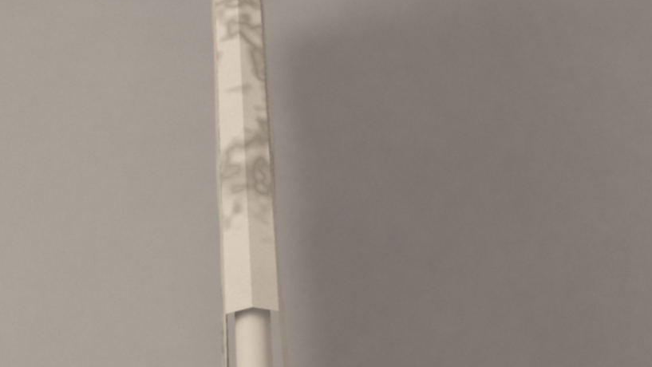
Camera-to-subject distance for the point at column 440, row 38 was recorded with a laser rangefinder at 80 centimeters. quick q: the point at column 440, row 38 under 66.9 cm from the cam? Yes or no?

no

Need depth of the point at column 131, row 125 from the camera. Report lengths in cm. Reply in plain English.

It's 75.6 cm away.

